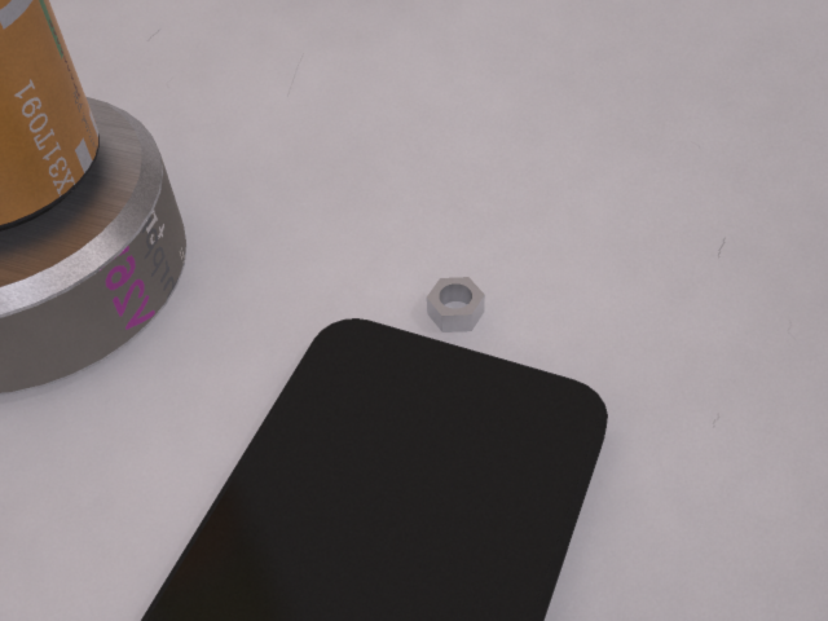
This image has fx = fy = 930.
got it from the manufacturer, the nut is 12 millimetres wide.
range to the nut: 202 millimetres
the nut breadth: 12 millimetres
